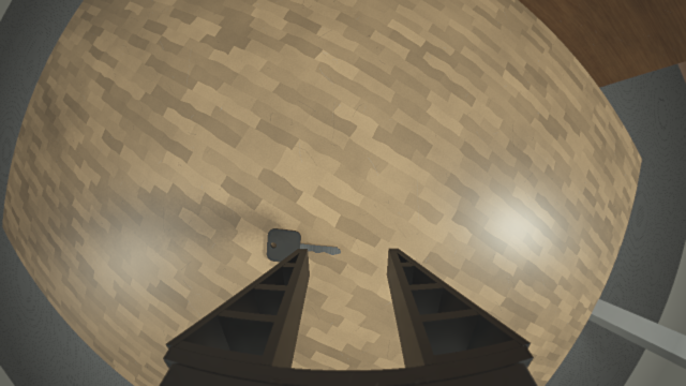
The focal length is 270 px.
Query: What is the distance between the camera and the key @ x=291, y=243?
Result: Approx. 17.3cm.
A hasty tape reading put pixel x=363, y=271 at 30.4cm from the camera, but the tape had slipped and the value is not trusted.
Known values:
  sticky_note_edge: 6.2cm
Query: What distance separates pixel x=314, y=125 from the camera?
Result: Approx. 17.4cm.
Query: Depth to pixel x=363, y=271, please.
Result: Approx. 18cm.
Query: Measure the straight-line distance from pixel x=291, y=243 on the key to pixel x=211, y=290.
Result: Approx. 7.3cm.
